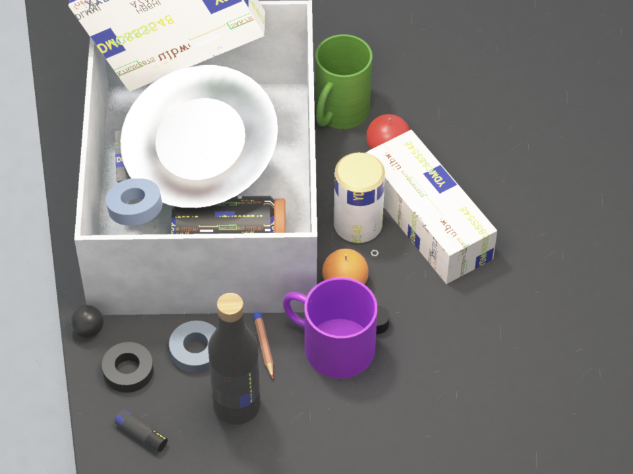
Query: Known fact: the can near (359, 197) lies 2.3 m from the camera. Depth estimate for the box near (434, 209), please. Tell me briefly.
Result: The depth is 2.34 m.
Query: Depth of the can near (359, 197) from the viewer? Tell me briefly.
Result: The depth is 2.3 m.
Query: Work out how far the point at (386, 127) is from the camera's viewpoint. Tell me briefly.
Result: The camera is 2.43 m from the point at (386, 127).
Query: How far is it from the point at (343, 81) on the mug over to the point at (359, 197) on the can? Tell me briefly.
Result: I get 0.2 m.
